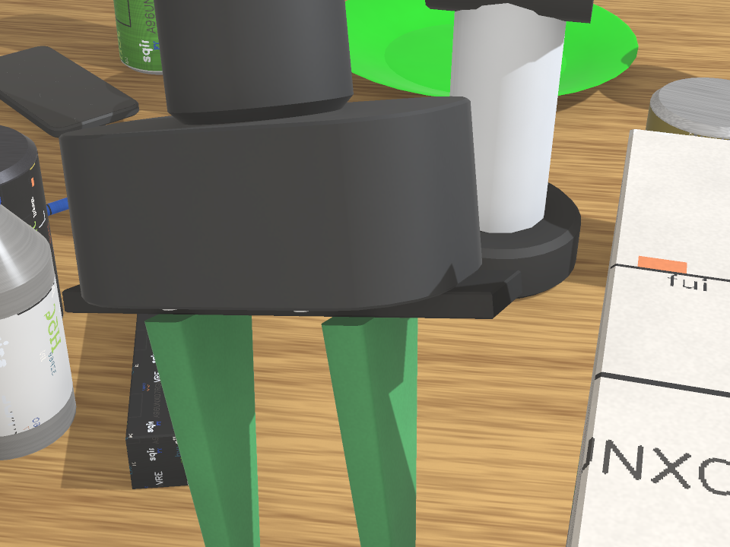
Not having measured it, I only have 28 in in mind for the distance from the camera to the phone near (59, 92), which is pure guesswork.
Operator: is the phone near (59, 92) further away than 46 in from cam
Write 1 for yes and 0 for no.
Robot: 0
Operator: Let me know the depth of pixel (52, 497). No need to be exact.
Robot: 21 in.
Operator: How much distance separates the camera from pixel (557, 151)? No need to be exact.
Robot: 33 in.
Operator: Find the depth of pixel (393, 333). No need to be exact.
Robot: 11 in.
